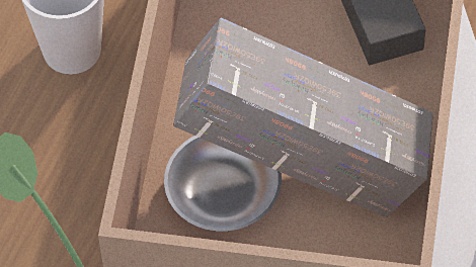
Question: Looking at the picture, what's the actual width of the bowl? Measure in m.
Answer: 0.09 m

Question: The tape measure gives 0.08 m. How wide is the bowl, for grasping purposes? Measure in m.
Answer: 0.08 m

